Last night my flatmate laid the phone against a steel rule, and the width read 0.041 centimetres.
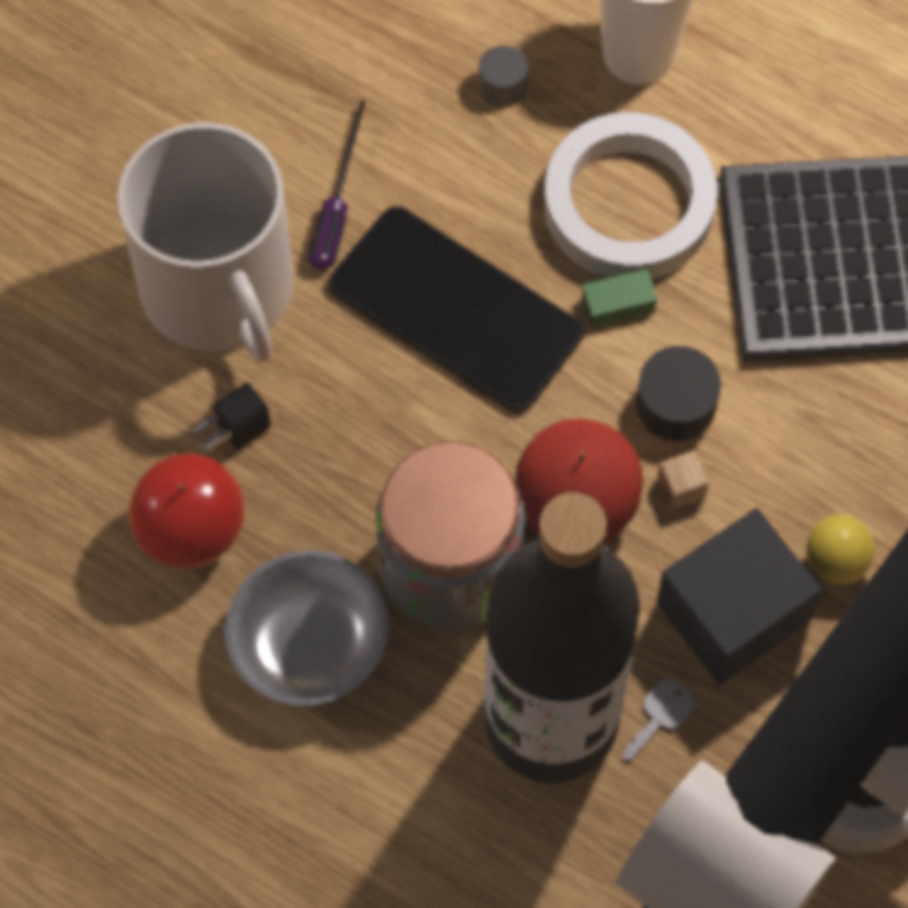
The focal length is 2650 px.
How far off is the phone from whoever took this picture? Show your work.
0.041 centimetres can't be right, so I'll go by the picture.
True size ≈ 6.8 cm
Edge pixels: (426, 353), (486, 262)
Size in the image = sqrt((486 - 426)^2 + (353 - 262)^2) = 109 px
Depth = focal length * true size / size in the image = 2650 * 6.8 / 109 = 165.3 cm
